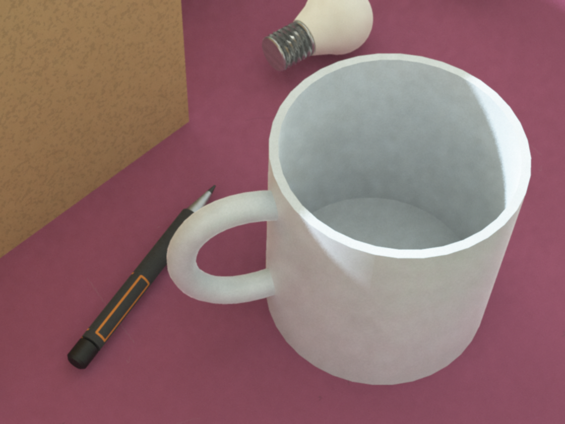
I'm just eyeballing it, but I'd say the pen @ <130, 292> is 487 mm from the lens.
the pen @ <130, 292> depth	405 mm.
